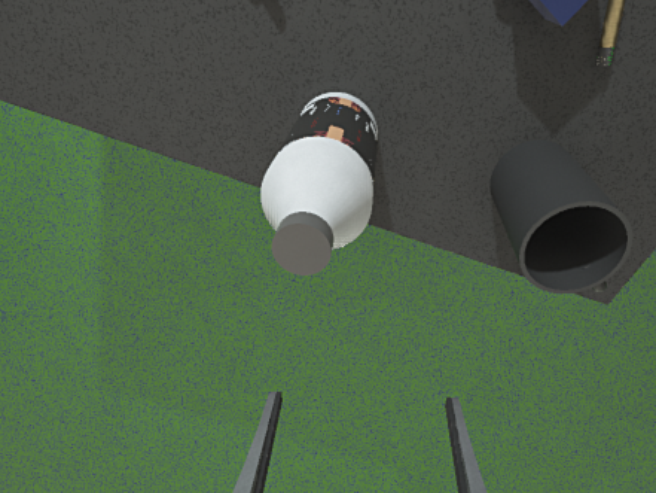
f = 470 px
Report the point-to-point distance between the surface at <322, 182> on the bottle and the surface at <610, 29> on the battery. 9.3 inches.
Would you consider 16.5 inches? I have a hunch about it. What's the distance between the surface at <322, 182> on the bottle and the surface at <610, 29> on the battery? 9.3 inches.
